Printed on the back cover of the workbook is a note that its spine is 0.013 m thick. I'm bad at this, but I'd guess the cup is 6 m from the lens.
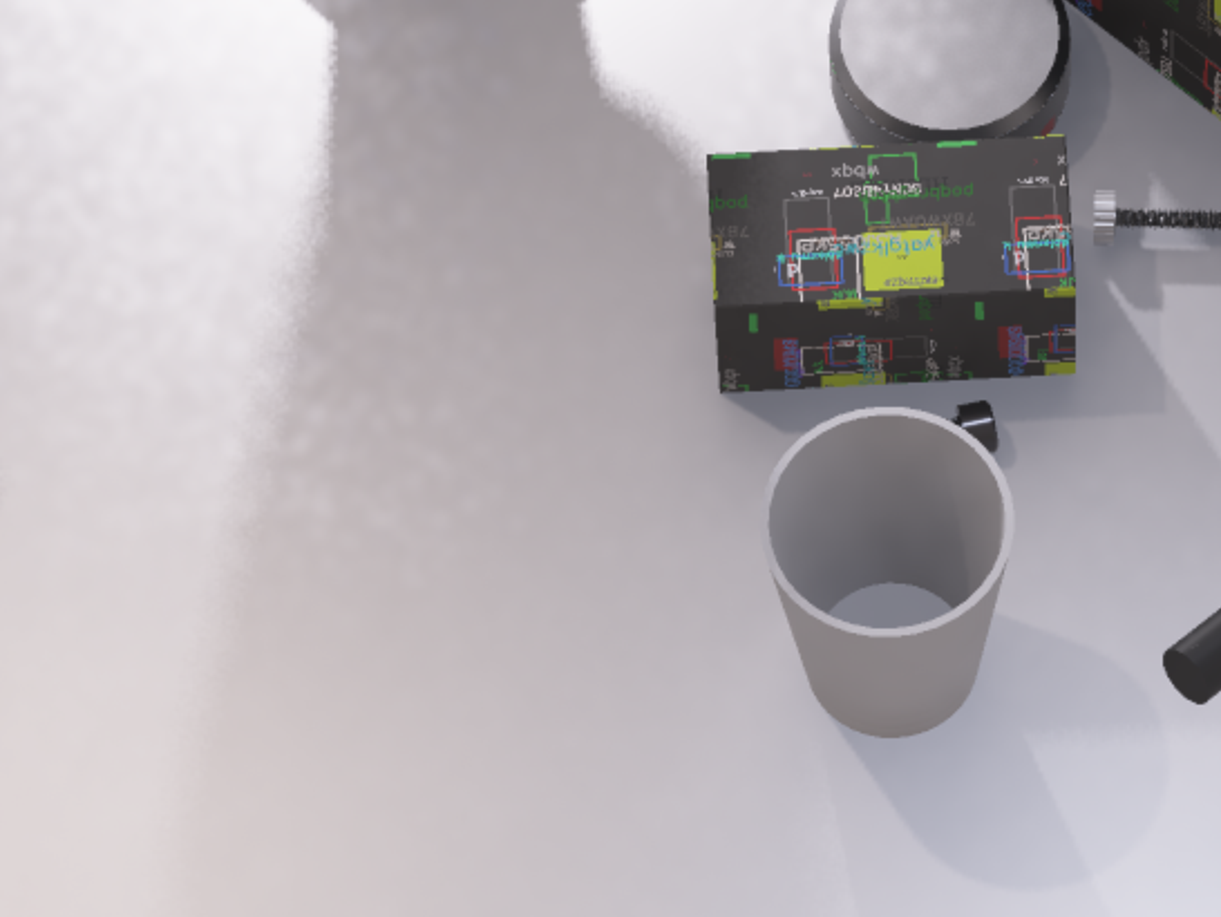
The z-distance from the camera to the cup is 3.69 m.
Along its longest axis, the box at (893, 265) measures 0.12 m.
